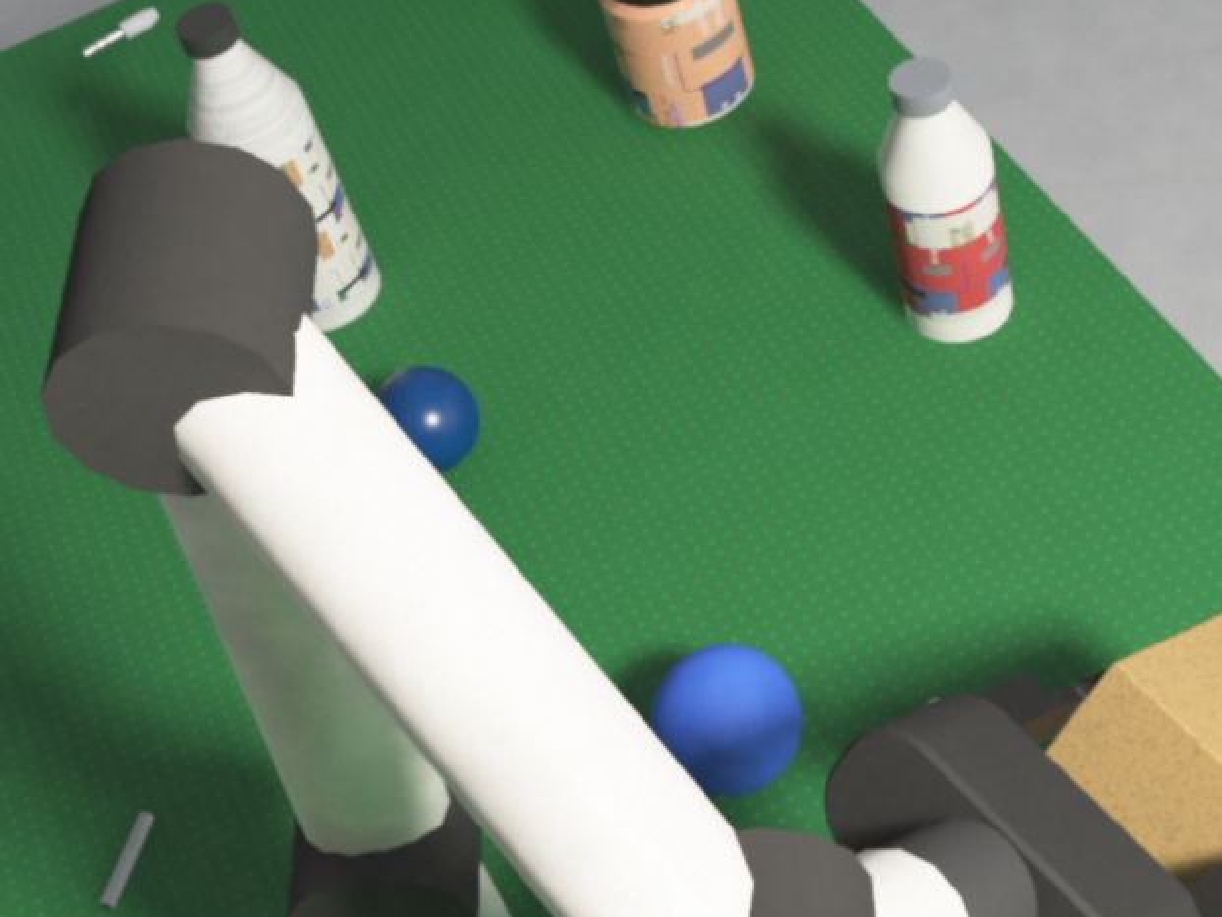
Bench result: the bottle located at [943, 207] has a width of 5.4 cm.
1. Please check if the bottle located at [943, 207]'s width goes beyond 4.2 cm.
Yes.
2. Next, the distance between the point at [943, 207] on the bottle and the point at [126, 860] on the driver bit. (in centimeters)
Approx. 49.2 cm.
